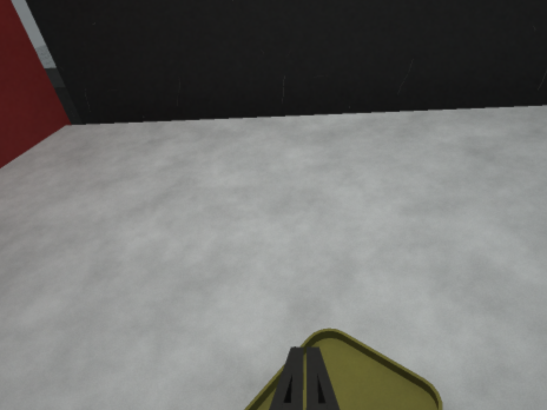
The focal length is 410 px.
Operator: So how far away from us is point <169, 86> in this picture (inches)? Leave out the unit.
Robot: 27.3
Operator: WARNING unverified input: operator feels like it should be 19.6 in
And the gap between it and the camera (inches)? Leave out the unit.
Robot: 27.3
